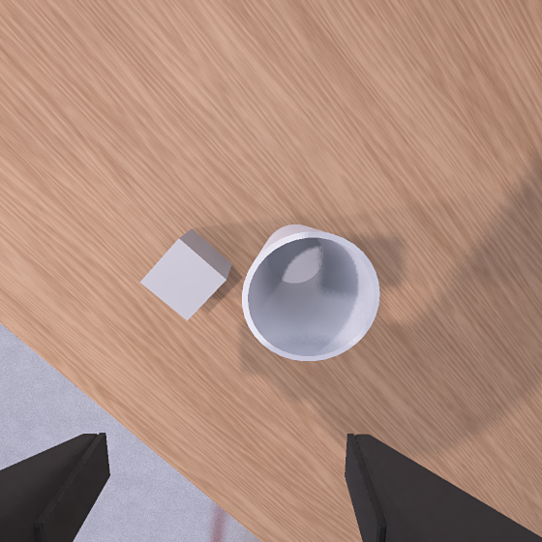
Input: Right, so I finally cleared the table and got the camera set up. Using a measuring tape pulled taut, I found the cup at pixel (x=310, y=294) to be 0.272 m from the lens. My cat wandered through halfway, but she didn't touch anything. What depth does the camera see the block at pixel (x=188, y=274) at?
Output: 0.251 m.
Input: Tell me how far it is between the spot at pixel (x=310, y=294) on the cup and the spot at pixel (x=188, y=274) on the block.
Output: 0.096 m.
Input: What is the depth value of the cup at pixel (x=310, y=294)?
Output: 0.272 m.
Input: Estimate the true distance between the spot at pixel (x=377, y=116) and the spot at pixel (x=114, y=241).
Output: 0.237 m.
